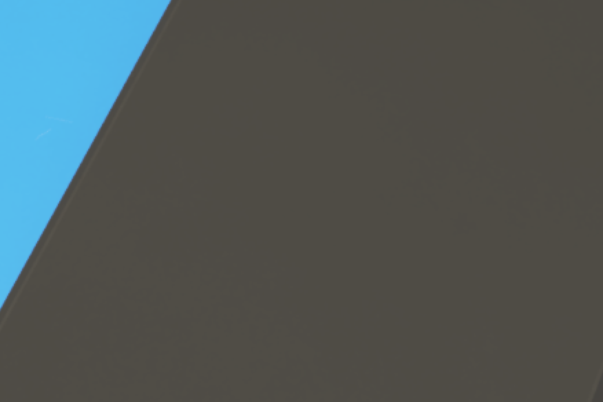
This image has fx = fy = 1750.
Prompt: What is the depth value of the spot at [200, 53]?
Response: About 23.8 centimetres.

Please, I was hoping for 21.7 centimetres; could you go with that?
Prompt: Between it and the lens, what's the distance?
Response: About 23.8 centimetres.

